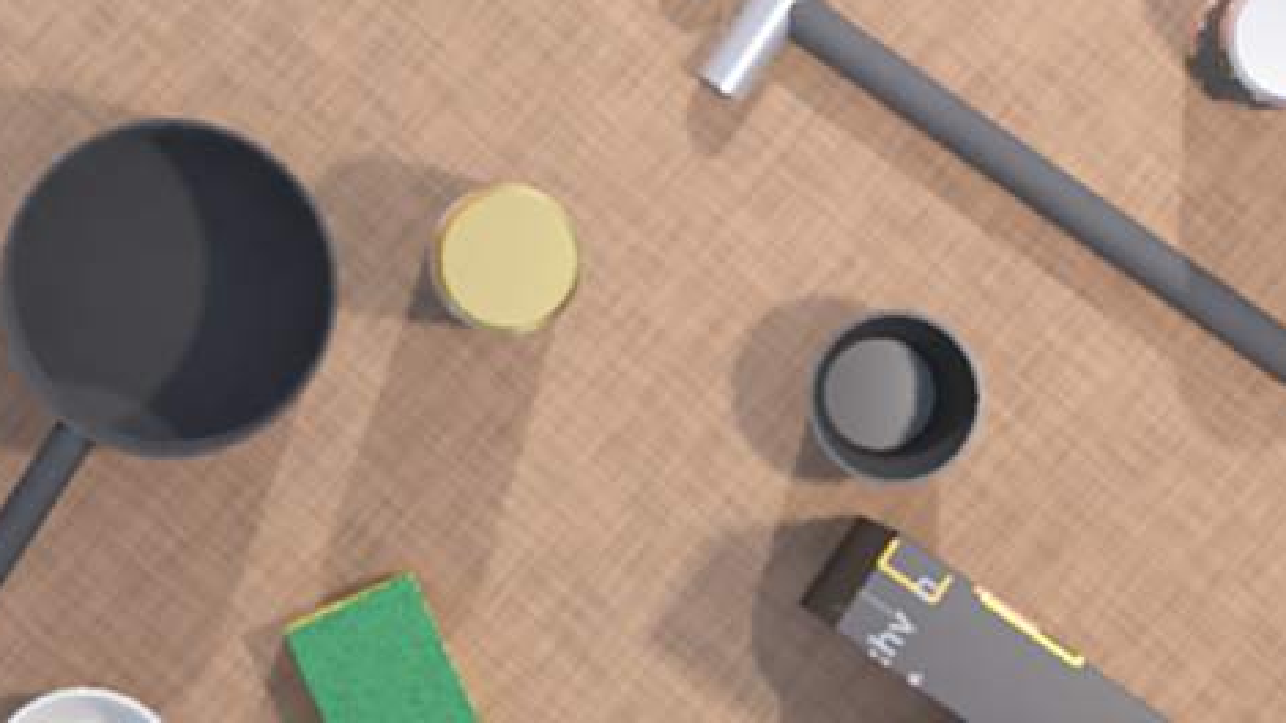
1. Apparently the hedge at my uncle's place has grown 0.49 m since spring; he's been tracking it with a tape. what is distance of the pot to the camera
Close to 2.6 m.
